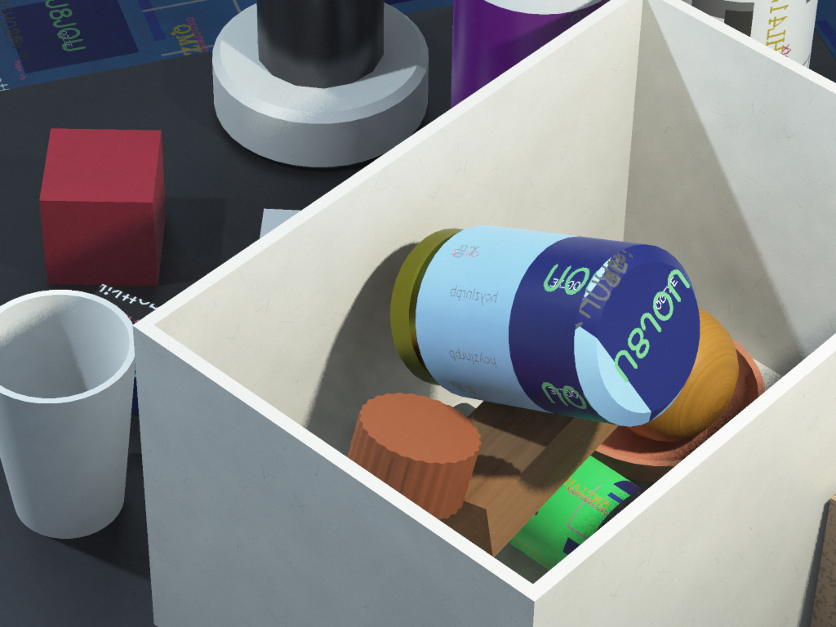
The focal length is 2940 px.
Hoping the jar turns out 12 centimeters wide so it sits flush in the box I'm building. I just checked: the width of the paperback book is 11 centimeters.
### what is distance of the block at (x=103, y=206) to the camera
133.8 centimeters

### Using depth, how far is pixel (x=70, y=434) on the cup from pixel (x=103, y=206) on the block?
16.8 centimeters

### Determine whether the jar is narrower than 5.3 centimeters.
no

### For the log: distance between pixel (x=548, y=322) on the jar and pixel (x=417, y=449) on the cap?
7 centimeters

